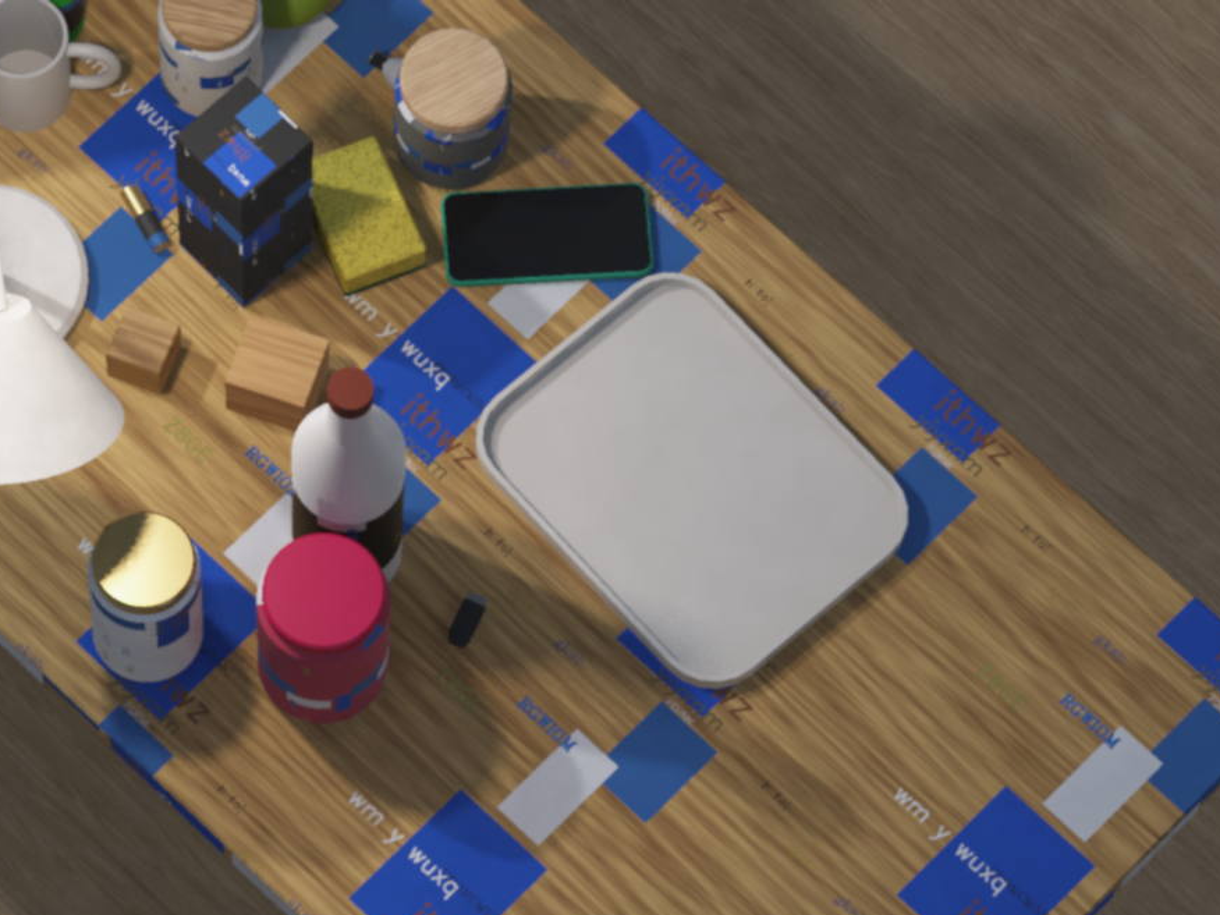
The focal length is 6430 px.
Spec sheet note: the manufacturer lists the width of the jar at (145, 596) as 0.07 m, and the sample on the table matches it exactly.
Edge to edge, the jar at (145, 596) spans 0.07 m.
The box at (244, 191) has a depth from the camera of 4.13 m.
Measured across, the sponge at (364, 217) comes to 0.06 m.
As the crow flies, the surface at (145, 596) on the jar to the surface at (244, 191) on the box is 0.27 m.
